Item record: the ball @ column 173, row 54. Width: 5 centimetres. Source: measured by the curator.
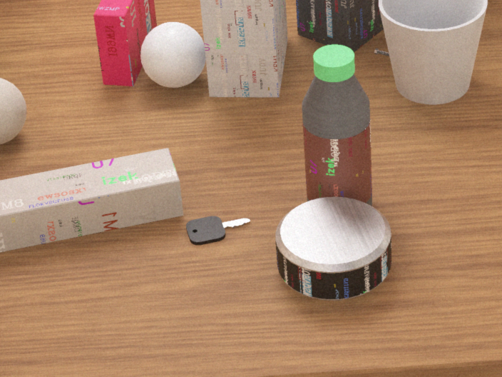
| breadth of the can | 8 centimetres |
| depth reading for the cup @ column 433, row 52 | 119 centimetres |
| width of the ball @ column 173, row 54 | 5 centimetres |
